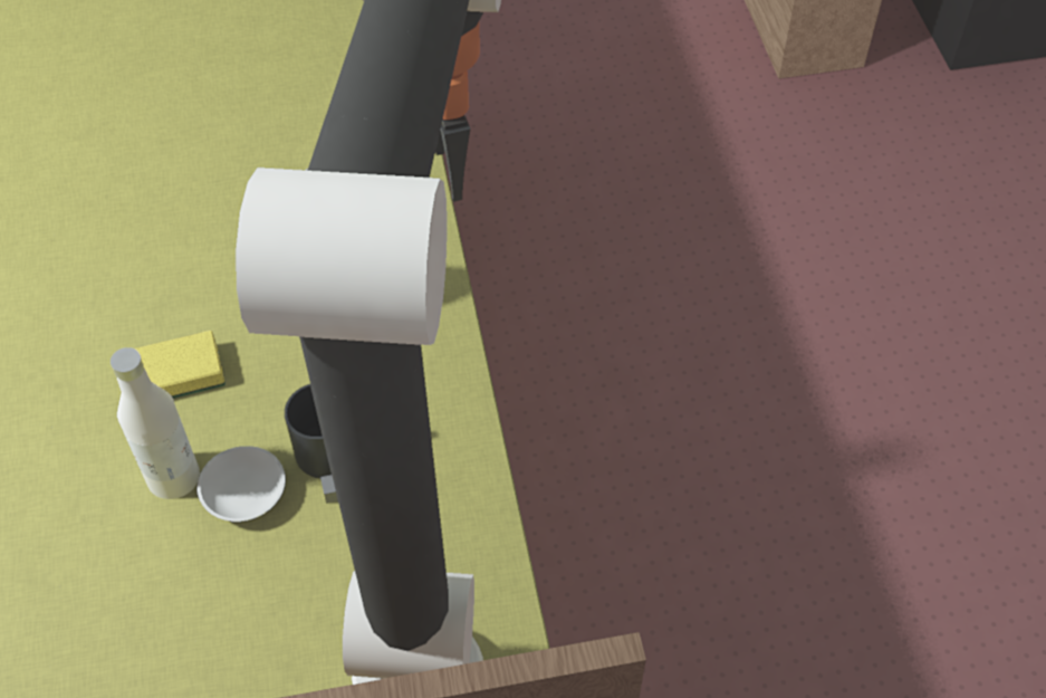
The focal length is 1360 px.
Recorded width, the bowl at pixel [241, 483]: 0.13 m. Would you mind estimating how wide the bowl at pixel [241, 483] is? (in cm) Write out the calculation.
True span ≈ 13.0 cm, as given
Answer: 13.0 cm
